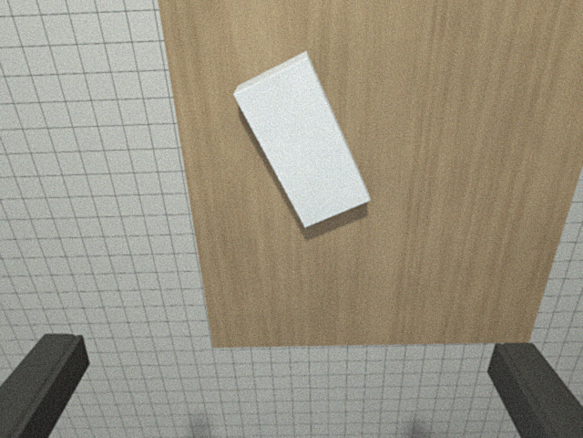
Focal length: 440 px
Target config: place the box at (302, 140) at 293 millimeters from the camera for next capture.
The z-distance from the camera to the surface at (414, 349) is 380 millimeters.
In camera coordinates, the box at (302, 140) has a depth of 264 millimeters.
